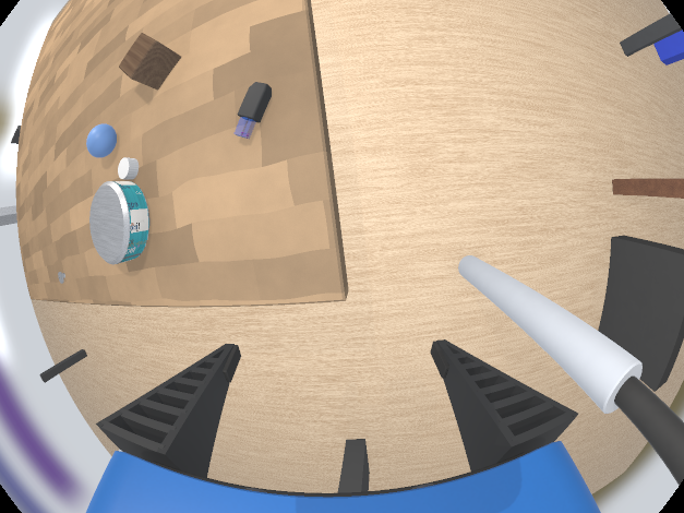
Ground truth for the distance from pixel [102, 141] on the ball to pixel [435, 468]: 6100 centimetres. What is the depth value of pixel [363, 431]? It's roughly 111.1 centimetres from the lens.
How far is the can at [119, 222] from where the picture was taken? That's 17.1 centimetres.
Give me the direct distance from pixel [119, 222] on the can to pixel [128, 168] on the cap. 5.9 centimetres or so.
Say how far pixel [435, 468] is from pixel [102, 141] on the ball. I think there's been a mix-up: it looks like 195 centimetres, not 6100 centimetres.
